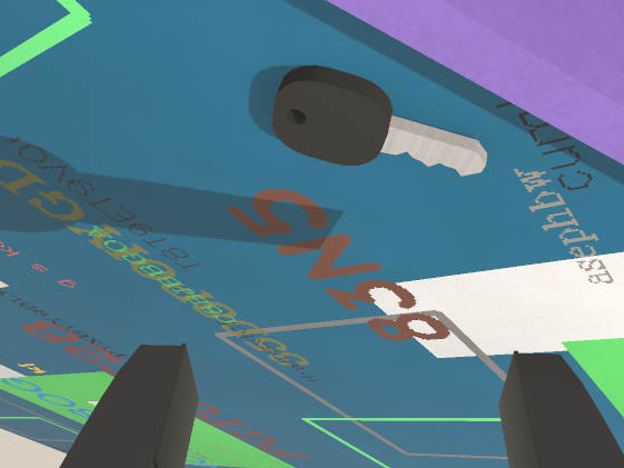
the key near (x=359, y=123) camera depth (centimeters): 11.9
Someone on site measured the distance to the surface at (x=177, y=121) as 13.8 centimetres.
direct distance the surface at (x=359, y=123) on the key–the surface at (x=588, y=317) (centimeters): 8.9
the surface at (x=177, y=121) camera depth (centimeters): 13.8
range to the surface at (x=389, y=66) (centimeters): 11.1
